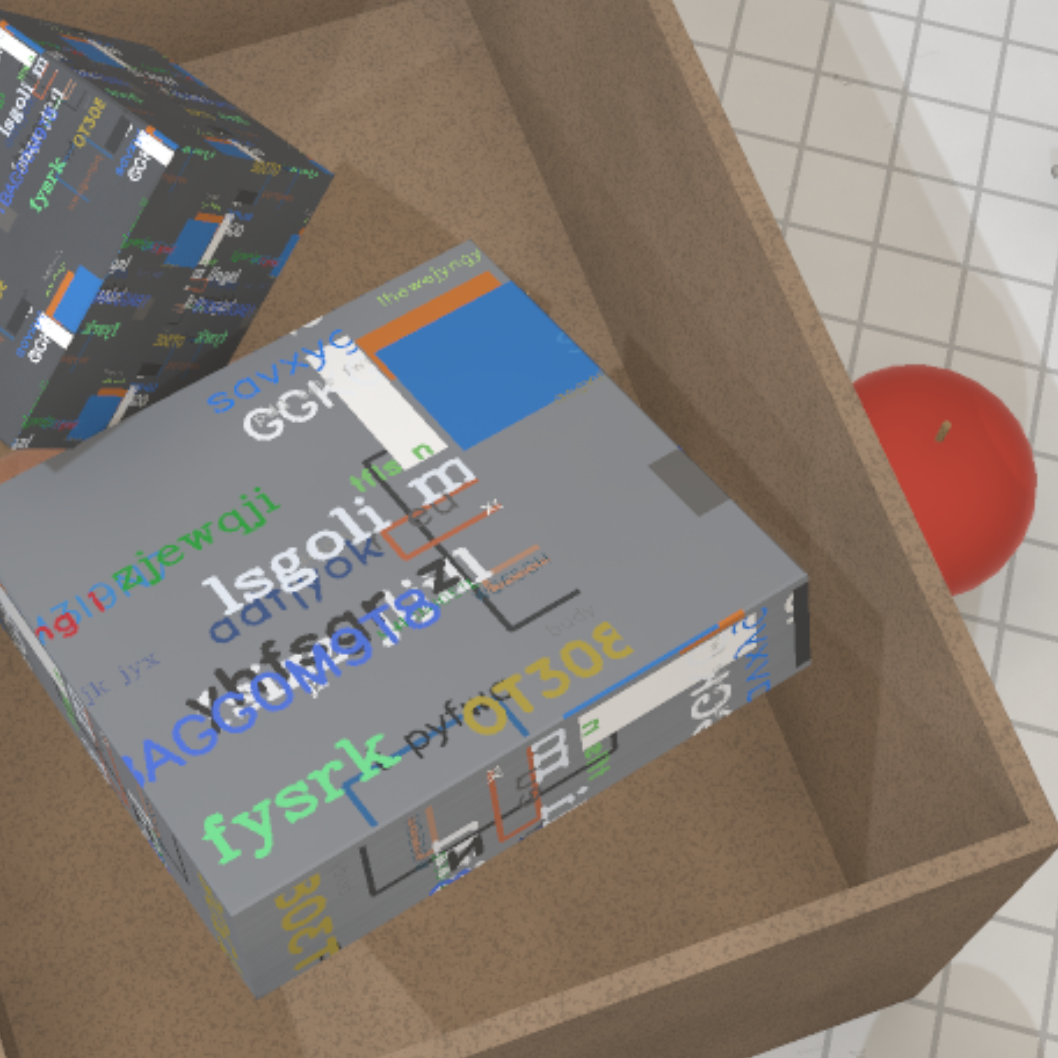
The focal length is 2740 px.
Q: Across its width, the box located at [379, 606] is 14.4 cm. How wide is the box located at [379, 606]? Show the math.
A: True span = 14.4 cm (given)
There's nothing to calculate: the width is 14.4 cm.
